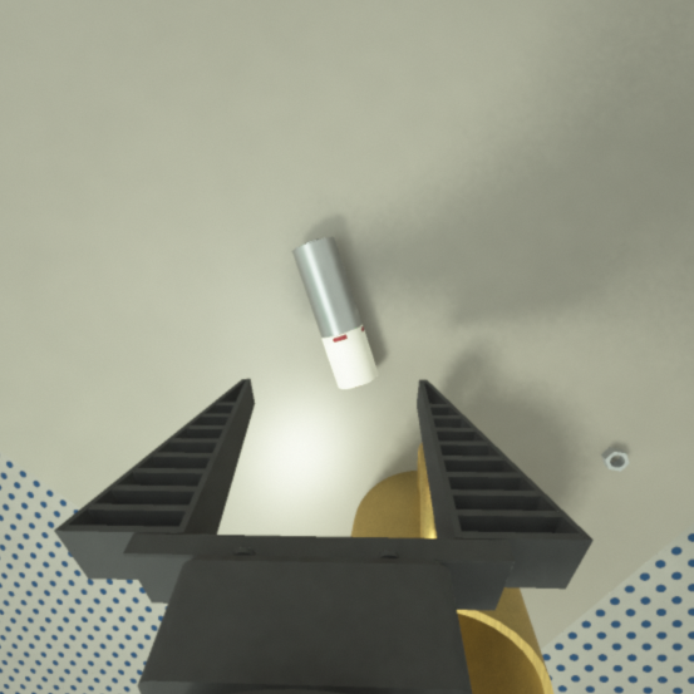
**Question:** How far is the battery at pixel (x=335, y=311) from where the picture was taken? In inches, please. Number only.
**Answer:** 7.2

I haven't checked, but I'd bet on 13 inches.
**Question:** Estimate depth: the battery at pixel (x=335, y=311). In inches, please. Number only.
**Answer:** 7.2

